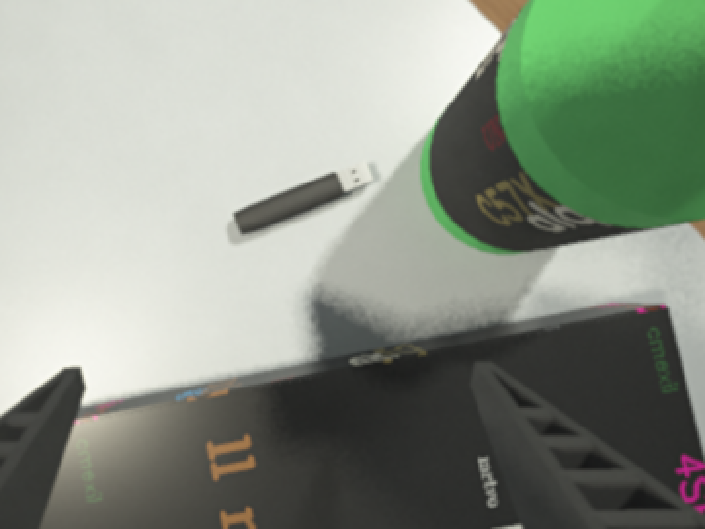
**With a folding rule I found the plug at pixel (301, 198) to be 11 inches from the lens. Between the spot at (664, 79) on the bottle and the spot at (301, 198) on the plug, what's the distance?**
approx. 7 inches

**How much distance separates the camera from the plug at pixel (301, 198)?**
11 inches

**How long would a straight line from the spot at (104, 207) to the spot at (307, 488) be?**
approx. 7 inches

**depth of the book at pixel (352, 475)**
approx. 10 inches

